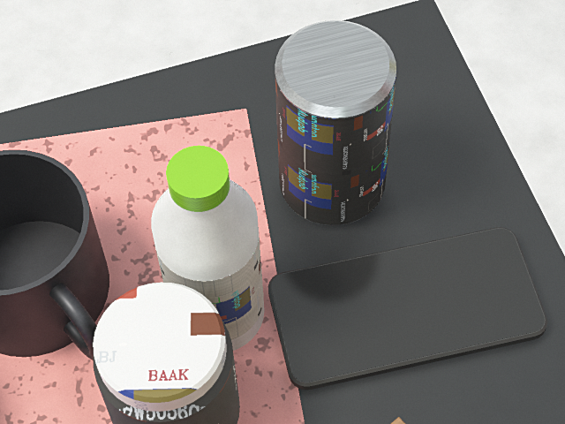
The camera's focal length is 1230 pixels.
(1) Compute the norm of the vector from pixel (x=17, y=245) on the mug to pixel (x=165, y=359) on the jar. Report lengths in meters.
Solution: 0.183 meters
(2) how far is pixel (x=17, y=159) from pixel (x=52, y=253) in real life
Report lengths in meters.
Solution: 0.073 meters
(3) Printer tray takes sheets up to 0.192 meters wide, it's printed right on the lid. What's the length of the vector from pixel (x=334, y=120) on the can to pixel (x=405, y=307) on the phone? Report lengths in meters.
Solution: 0.129 meters
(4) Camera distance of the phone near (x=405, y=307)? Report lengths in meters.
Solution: 0.712 meters
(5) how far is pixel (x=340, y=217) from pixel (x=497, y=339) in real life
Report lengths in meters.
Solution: 0.119 meters
